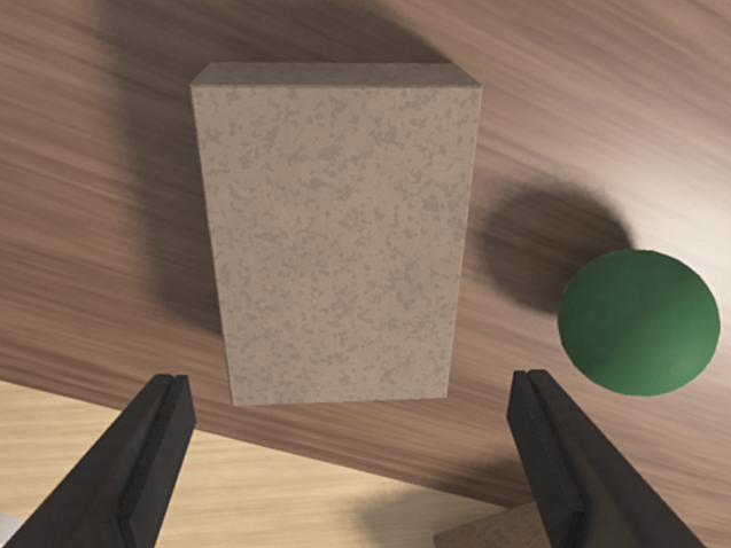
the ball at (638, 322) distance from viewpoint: 22.6 centimeters.
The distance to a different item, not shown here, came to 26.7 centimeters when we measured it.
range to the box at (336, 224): 20.9 centimeters.
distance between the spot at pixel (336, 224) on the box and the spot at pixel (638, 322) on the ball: 12.7 centimeters.
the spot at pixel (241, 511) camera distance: 35.2 centimeters.
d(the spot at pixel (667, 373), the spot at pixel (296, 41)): 19.9 centimeters.
